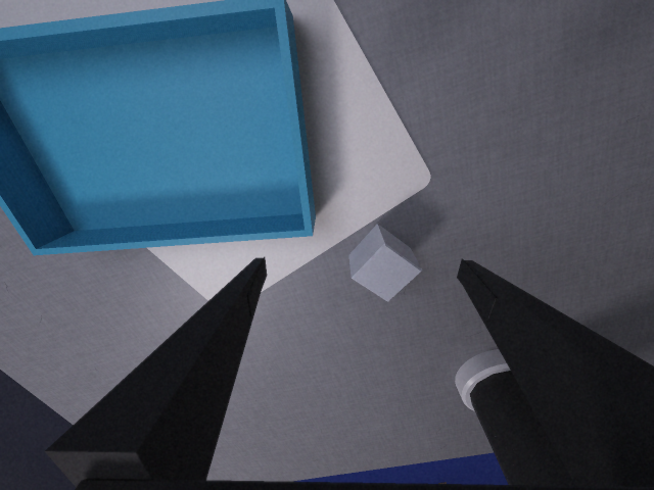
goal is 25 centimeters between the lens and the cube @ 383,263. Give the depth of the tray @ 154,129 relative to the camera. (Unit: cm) 19.6
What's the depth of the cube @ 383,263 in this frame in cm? 20.4
